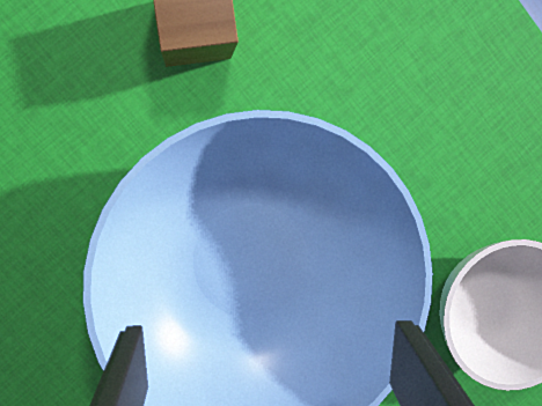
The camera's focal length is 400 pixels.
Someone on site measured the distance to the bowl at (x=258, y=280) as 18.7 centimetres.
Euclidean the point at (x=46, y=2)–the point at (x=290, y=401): 19.8 centimetres
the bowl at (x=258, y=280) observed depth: 18.7 centimetres
